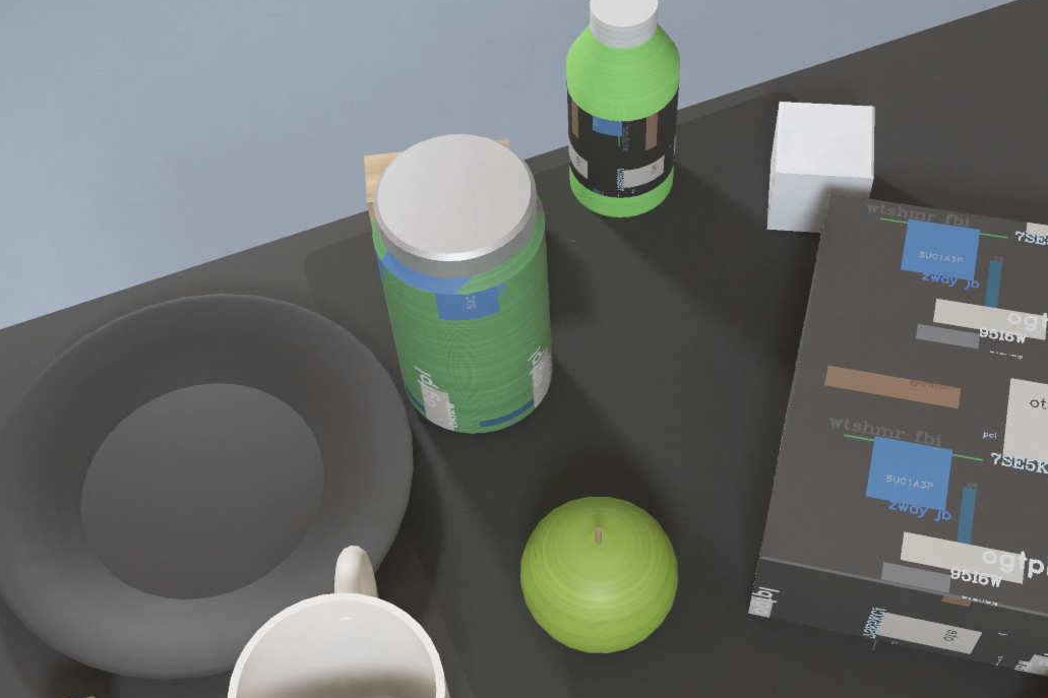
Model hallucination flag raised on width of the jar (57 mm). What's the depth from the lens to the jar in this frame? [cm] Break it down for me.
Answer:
Physical size ≈ 6.8 cm
Edge pixels: (383, 288), (547, 279)
Size in pixels = √((547 - 383)² + (288 - 279)²) = 164 px
Focal length ≈ 1470 px
Distance from the camera = focal length × physical size / size in pixels = 1470 × 6.8 / 164 = 61.0 cm
